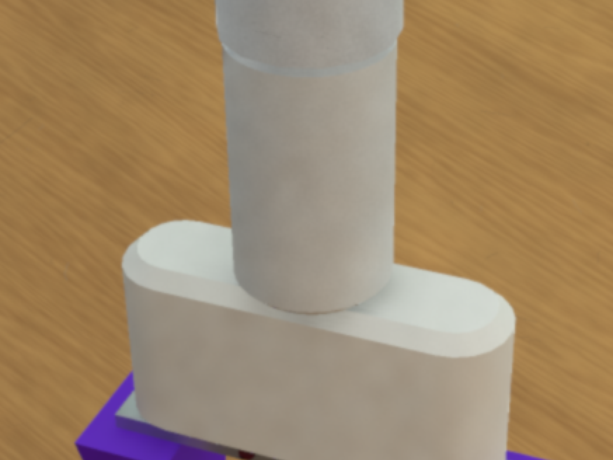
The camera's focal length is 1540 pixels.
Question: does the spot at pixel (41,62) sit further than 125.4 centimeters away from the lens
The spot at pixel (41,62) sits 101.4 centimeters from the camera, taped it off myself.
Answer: no

